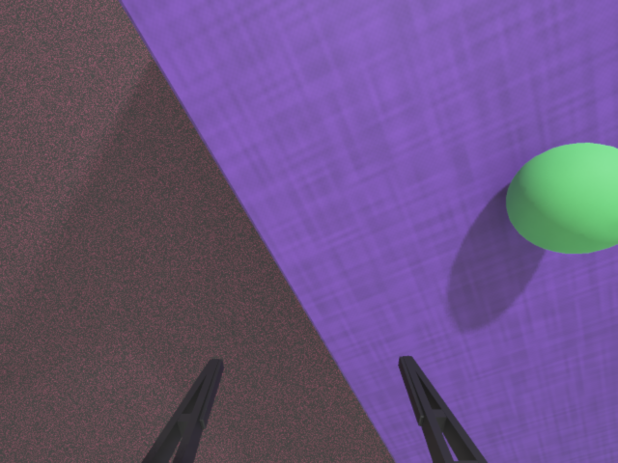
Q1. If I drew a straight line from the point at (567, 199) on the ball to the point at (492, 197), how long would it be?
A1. 0.05 metres

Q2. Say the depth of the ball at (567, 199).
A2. 0.136 metres

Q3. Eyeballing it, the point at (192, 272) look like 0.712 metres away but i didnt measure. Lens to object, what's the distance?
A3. 1.159 metres

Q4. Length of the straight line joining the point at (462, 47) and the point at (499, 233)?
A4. 0.114 metres

